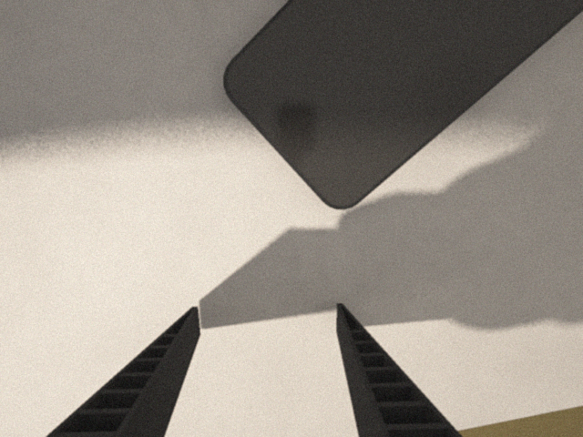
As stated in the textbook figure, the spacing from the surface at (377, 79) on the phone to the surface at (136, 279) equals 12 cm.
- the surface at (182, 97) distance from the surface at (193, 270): 7 cm
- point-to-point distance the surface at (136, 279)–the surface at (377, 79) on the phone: 12 cm
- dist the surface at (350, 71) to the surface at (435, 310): 10 cm
